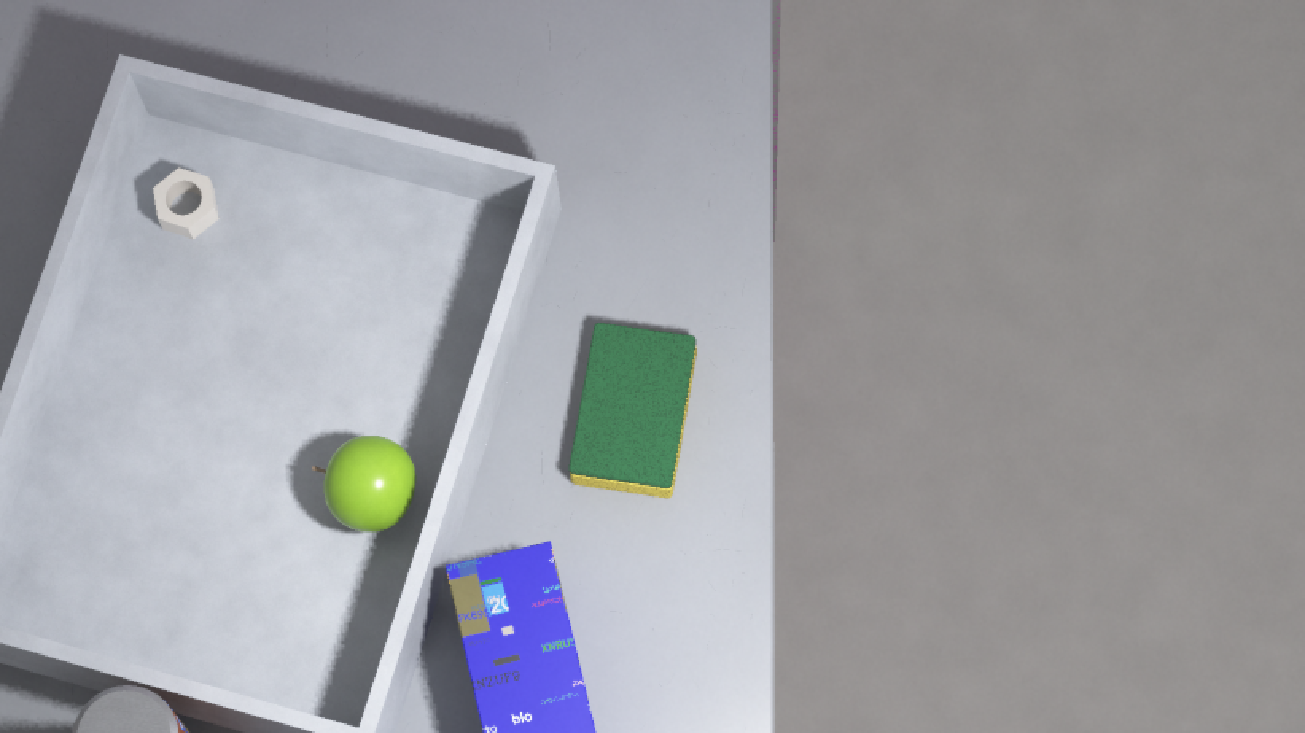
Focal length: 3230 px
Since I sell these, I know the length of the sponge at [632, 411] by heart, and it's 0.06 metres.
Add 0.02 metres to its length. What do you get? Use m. 0.08
